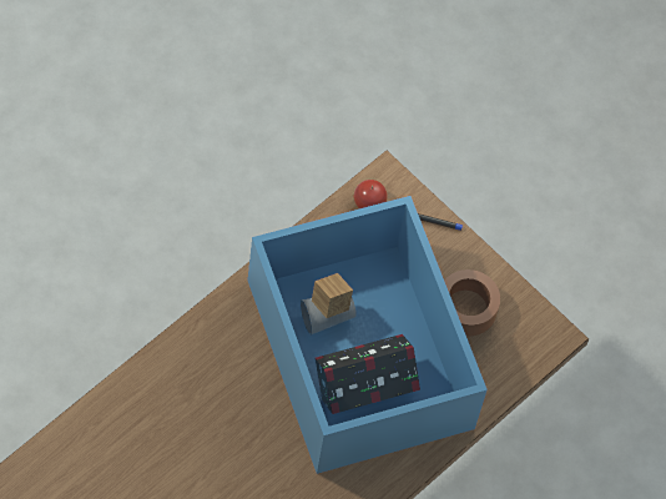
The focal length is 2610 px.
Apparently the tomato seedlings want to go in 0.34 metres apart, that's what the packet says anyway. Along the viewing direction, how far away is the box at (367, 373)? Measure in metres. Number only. 4.62
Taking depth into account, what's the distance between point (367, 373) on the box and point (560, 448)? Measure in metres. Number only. 0.98
